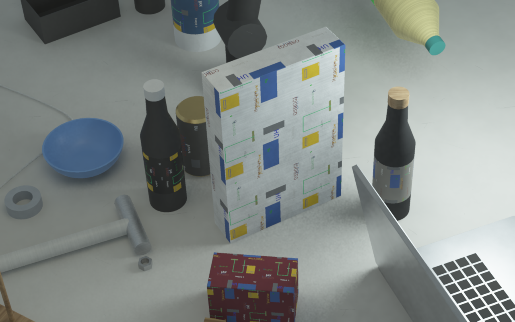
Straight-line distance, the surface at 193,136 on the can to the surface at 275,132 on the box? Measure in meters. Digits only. 0.19
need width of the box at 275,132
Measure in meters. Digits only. 0.21
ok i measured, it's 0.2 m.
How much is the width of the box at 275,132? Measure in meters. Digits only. 0.2
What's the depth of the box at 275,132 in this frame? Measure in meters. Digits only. 1.43
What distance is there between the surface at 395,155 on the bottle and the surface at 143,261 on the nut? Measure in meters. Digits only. 0.39
